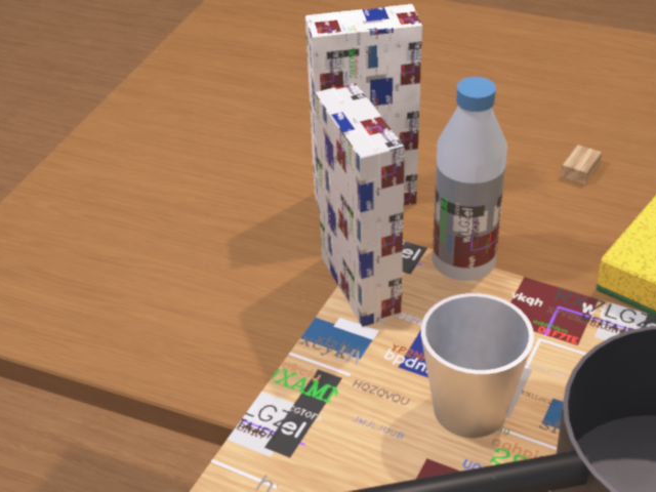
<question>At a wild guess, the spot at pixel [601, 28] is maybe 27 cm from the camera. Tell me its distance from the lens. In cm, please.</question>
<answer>123.1 cm from the camera.</answer>
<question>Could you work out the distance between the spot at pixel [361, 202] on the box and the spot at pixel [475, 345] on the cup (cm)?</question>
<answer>That's roughly 14 cm.</answer>
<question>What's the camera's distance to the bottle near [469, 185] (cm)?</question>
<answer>That's 84.1 cm.</answer>
